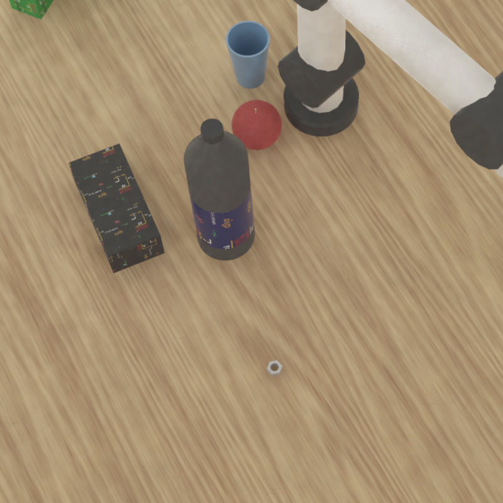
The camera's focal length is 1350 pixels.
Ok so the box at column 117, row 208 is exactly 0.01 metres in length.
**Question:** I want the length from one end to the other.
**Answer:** 0.01 metres can't be right. It looks like about 0.18 metres.

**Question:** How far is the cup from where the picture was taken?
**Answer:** Approximately 2.15 metres.

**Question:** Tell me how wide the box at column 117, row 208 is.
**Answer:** Approximately 0.08 metres.

